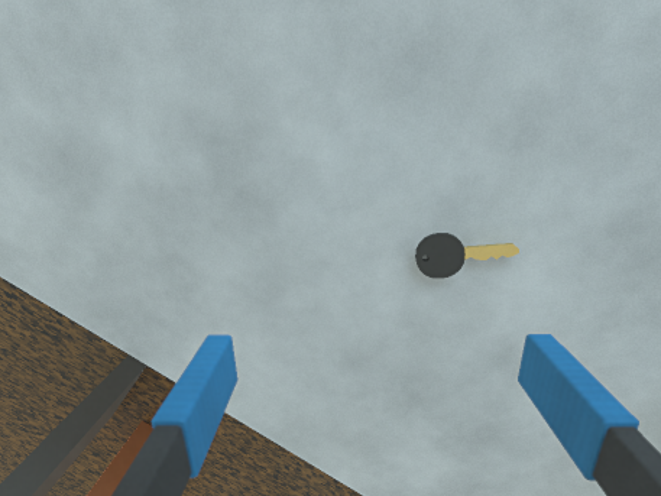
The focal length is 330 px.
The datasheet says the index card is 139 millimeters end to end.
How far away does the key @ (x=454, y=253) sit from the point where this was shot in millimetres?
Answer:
179 millimeters
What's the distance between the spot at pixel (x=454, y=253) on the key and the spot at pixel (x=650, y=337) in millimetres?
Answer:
127 millimeters
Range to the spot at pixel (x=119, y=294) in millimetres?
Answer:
215 millimeters
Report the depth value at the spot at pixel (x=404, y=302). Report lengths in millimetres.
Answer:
197 millimeters
